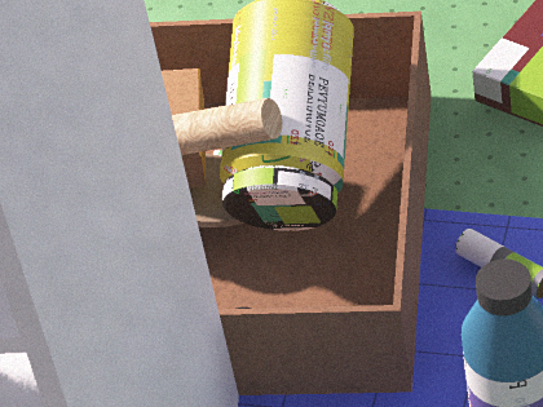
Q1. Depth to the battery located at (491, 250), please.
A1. It's roughly 1.398 metres from the lens.

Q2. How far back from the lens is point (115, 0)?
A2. Around 1.077 metres.

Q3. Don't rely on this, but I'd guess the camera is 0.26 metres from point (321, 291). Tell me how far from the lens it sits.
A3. That's 1.414 metres.

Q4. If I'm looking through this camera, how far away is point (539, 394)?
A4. I'd say 1.253 metres.

